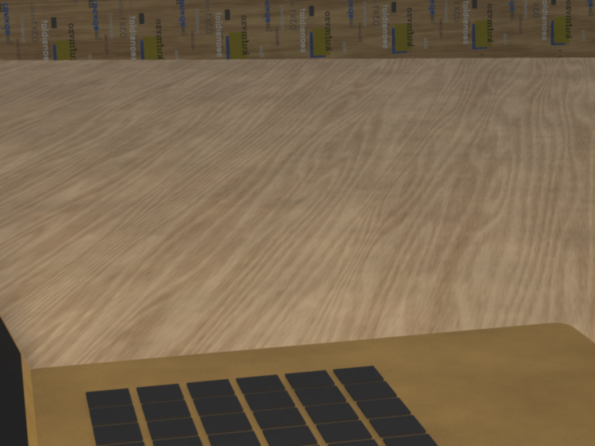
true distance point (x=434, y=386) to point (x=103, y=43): 2822 mm
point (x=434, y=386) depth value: 568 mm
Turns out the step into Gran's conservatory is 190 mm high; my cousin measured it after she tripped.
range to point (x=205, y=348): 661 mm
